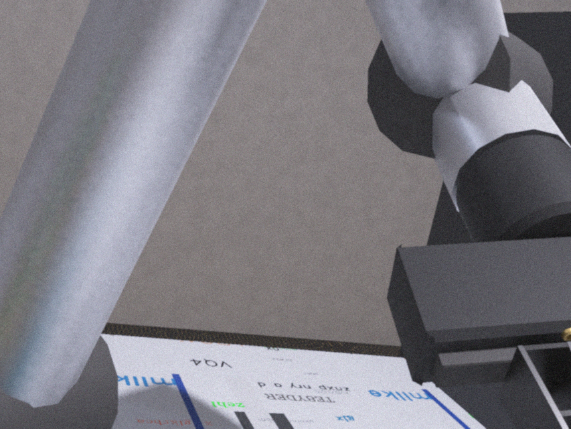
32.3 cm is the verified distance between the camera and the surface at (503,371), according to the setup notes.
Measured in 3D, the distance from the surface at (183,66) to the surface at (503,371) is 19.1 cm.
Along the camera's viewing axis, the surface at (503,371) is 32.3 cm out.
